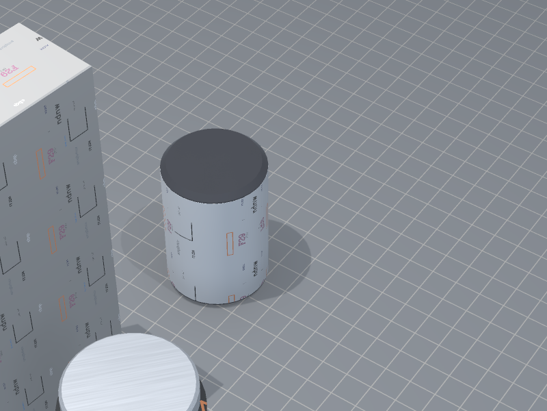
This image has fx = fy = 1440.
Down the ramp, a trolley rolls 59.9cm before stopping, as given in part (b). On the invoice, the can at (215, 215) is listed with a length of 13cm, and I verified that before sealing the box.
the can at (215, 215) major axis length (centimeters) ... 13
